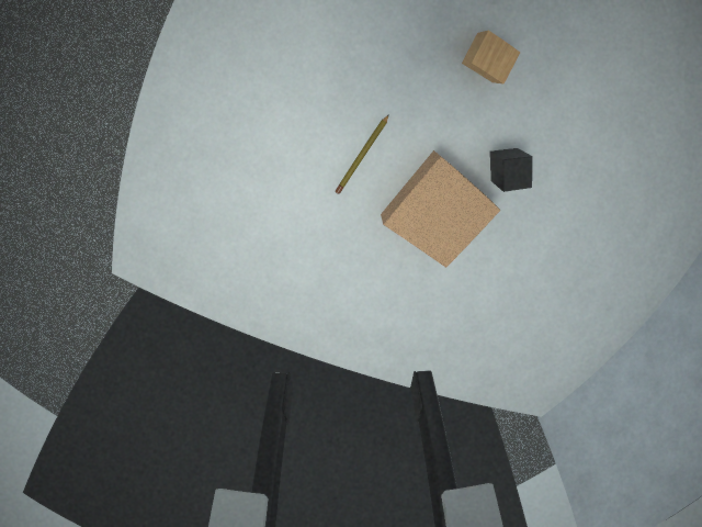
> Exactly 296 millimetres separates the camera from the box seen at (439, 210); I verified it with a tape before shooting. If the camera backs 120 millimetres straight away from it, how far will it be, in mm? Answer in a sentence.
Going by the figure you gave, it's 416 millimetres.
